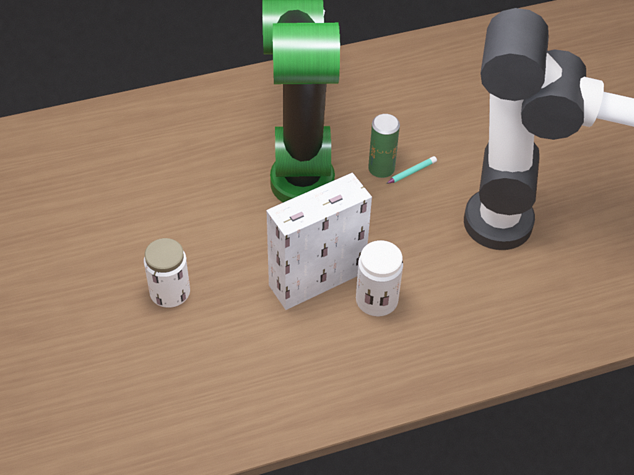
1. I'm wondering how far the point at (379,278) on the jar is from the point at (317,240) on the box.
I'd say 0.13 metres.
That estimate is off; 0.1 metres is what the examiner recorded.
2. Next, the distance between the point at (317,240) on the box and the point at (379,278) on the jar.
0.1 metres, going by the figure you gave.
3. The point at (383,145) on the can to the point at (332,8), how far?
It comes to 1.45 metres.
